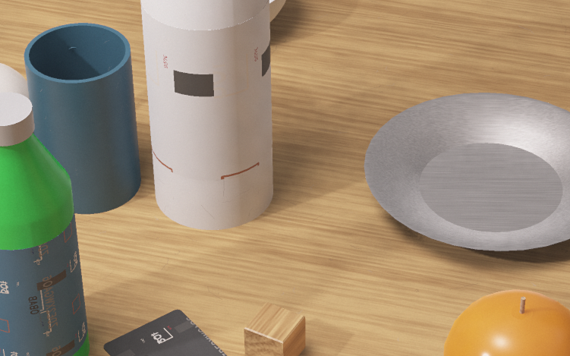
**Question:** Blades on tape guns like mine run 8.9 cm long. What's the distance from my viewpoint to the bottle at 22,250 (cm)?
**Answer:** approx. 94.9 cm

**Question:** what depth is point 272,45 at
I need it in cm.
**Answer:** approx. 128.2 cm

